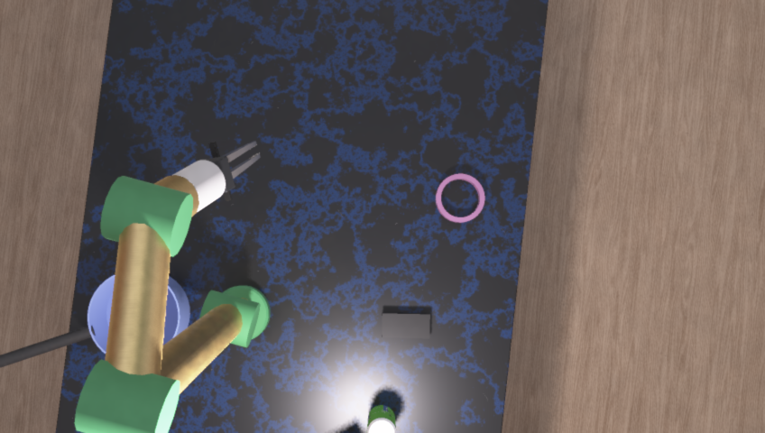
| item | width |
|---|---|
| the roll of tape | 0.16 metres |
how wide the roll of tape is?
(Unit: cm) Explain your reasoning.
Actual size = 16.0 cm (from the question)
So the width is 16.0 cm.
